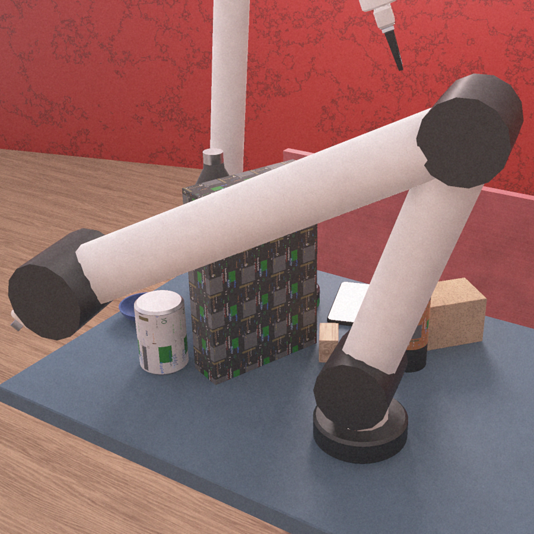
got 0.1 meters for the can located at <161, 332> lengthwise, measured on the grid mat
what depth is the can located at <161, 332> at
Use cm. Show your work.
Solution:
Real span ~ 10.0 cm (from the question)
Edges: (158, 291), (165, 374)
Apparent span = sqrt((165 - 158)**2 + (374 - 291)**2) = 83 px
Focal length ~ 840 px
Distance from the camera = focal length * real span / apparent span = 840 * 10.0 / 83 = 101.2 cm
